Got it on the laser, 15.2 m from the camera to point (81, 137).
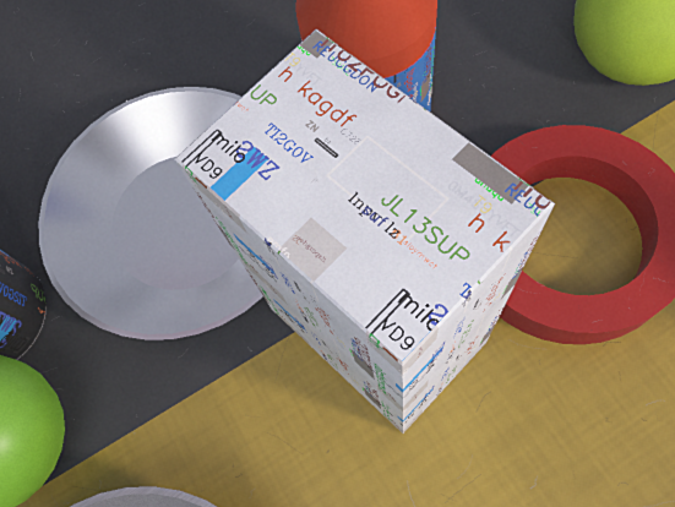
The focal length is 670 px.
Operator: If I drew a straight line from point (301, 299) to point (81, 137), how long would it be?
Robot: About 8.7 inches.
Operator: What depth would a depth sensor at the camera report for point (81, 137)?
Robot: 15.2 m can't be right. It looks like about 15.2 inches.
